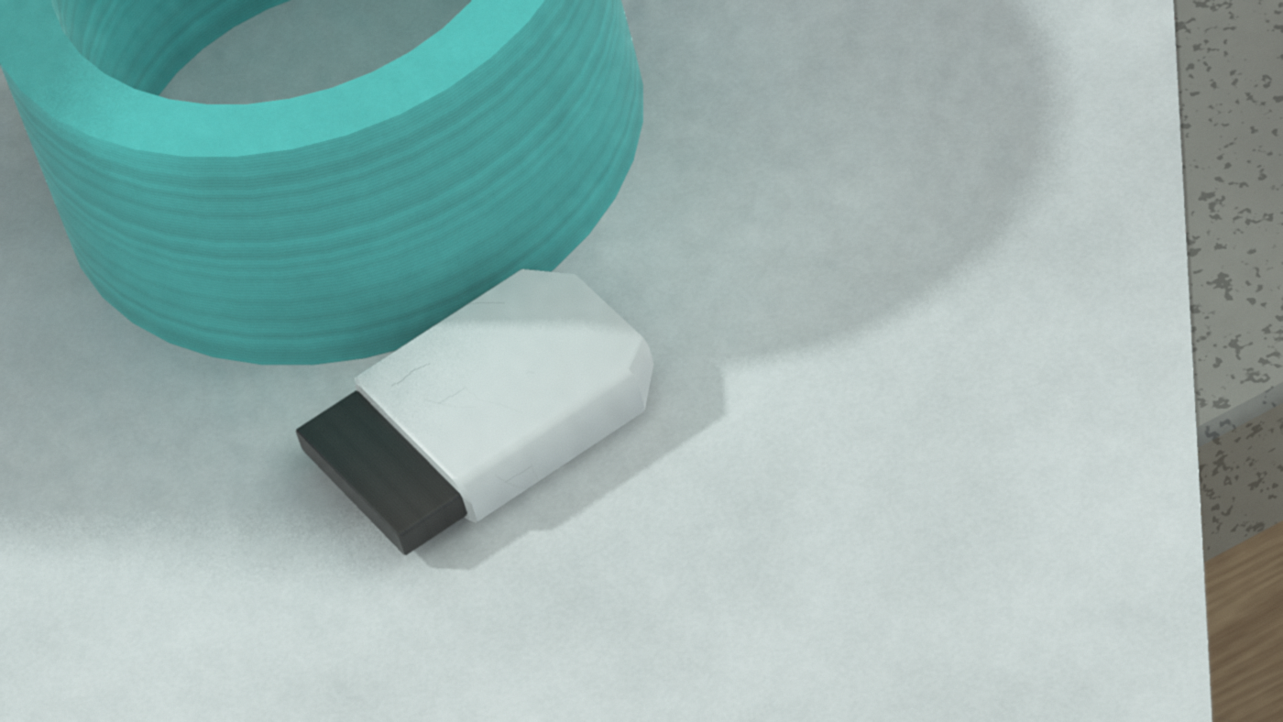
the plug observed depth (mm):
802
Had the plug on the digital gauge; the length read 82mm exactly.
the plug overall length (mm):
82
